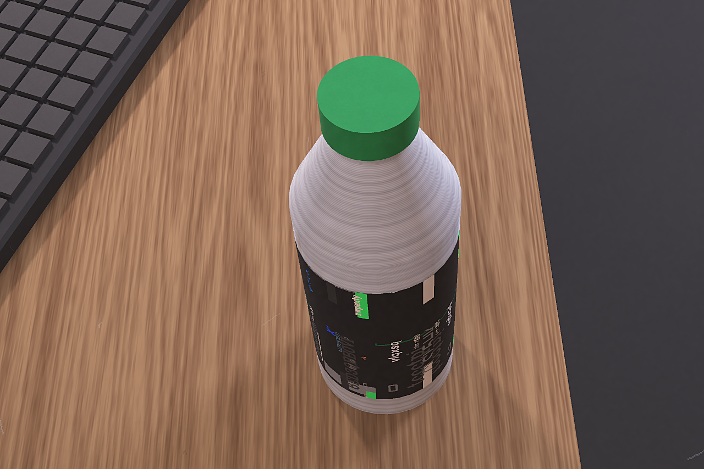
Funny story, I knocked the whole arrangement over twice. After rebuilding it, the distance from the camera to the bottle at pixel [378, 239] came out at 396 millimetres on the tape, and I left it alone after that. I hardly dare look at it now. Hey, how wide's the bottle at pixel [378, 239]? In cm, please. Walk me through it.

Depth = 39.6 cm (from the question)
Endpoints: (293, 230), (459, 238)
Apparent span = sqrt((459 - 293)**2 + (238 - 230)**2) = 166 px
Focal length ~ 1000 px
True span = depth * apparent span / focal length = 39.6 * 166 / 1000 = 6.6 cm
